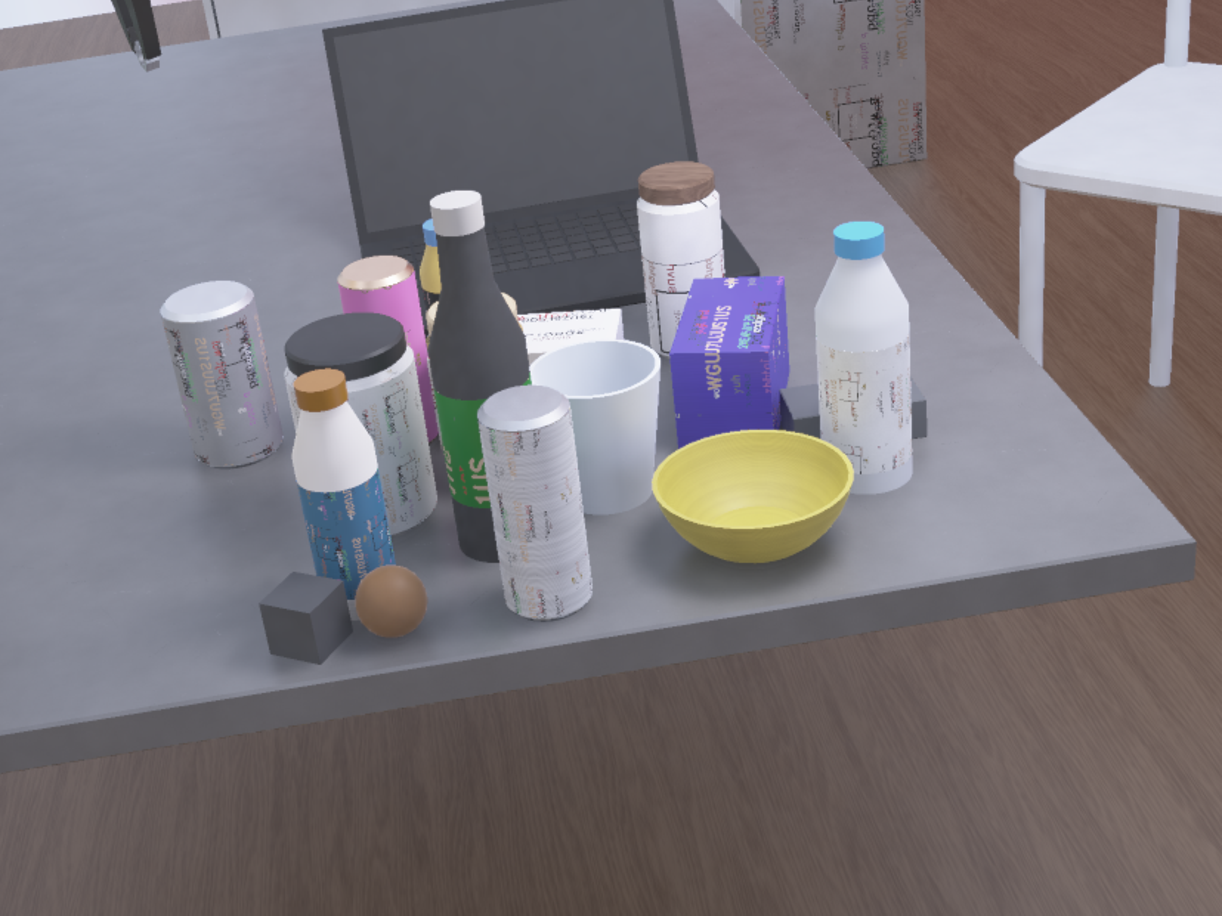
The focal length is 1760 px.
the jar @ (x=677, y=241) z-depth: 50 in
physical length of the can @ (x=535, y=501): 6 in
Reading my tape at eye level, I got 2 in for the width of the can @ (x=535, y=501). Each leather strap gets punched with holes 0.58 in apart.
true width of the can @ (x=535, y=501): 2 in
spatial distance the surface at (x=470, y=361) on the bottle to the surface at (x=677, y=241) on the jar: 11 in
